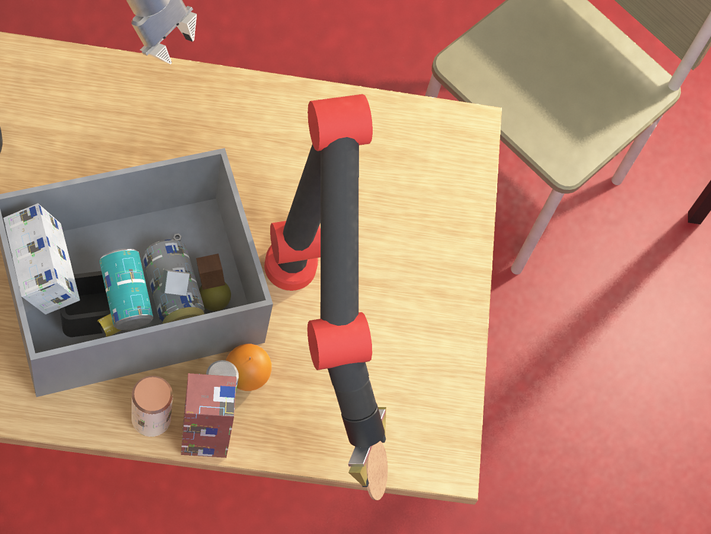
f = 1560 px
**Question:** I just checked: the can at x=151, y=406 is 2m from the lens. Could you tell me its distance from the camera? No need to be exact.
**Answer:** 2m from the camera.

